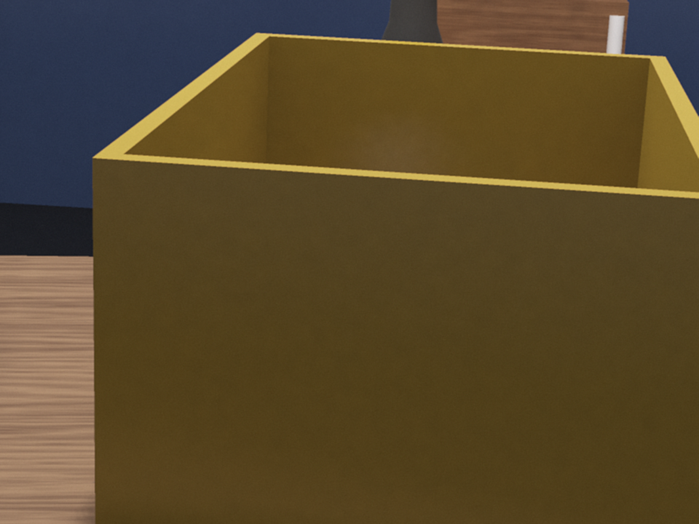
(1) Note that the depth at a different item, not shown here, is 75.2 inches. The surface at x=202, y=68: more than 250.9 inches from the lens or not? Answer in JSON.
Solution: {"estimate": false}
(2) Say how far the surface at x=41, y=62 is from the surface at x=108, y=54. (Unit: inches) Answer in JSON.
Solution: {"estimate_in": 8}
